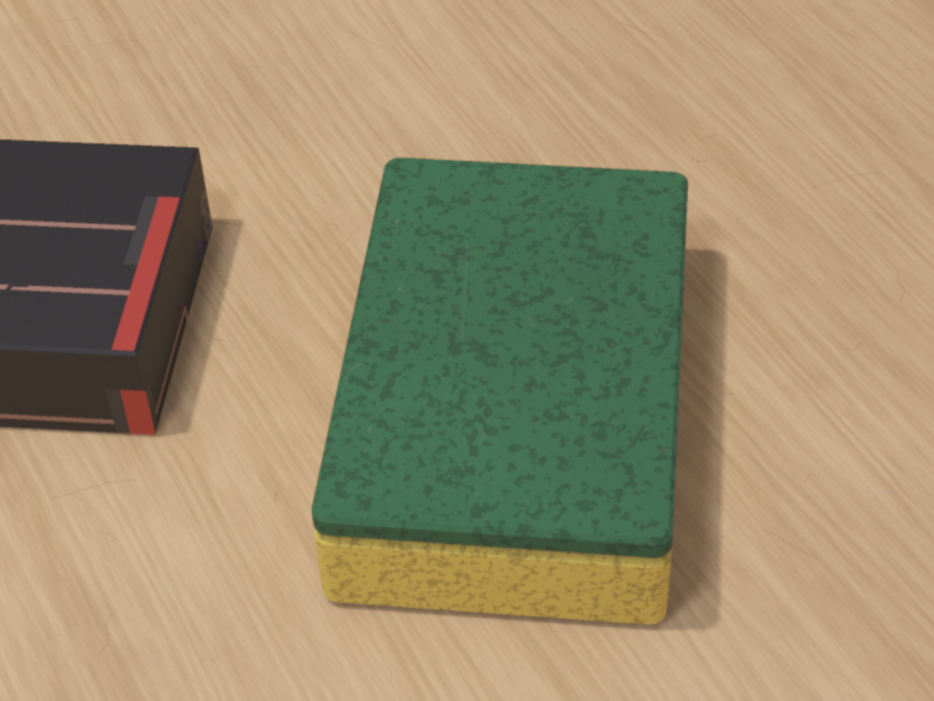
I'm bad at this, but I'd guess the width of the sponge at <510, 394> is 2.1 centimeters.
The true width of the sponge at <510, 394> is 7 centimeters.
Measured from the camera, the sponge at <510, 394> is 38.1 centimeters away.
